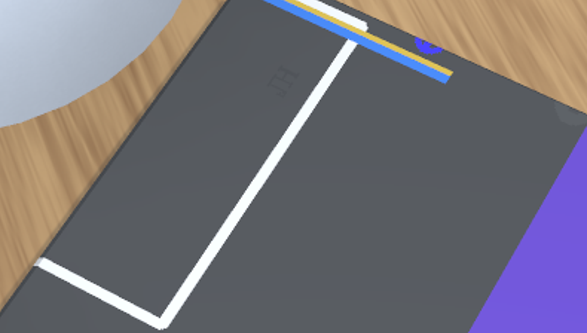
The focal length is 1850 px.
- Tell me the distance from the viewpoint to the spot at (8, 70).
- Roughly 26.7 cm.
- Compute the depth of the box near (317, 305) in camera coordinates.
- Roughly 23.2 cm.
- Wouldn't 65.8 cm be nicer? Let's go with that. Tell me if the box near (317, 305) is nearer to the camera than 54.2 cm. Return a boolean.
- True
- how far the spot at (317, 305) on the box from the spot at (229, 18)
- Roughly 4.6 cm.
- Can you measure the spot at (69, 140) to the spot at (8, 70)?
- Roughly 1.6 cm.
